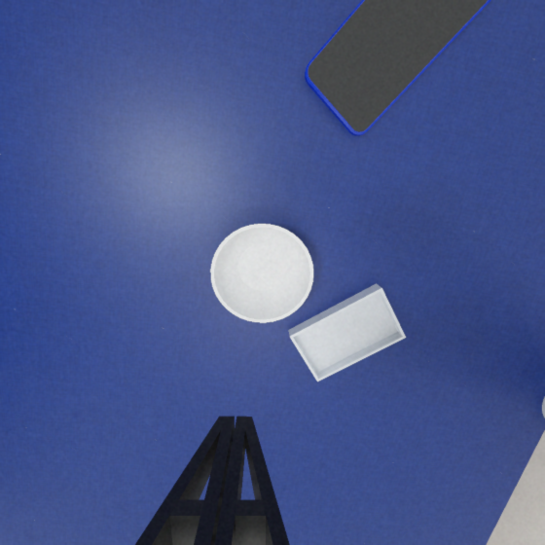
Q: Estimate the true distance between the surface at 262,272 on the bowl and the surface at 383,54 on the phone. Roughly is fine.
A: Around 22 cm, point to point.
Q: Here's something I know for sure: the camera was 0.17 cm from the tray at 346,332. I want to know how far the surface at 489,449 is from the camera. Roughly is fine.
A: It's about 37 cm away.
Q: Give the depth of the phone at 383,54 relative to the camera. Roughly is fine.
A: That's 24 cm.
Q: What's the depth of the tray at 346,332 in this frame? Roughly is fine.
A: It looks closer to 31 cm, so I'd double-check that 0.17 cm.
